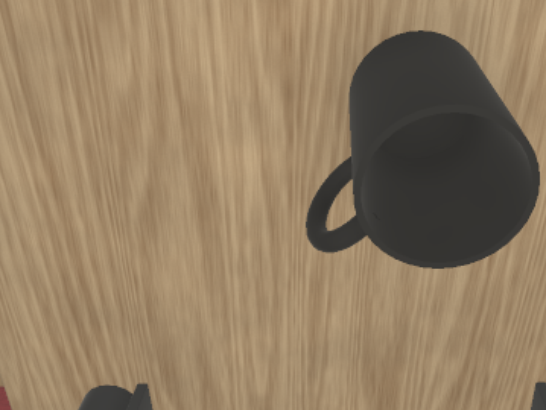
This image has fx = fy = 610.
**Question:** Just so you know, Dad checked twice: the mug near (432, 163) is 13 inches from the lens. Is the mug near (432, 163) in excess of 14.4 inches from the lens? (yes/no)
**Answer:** No

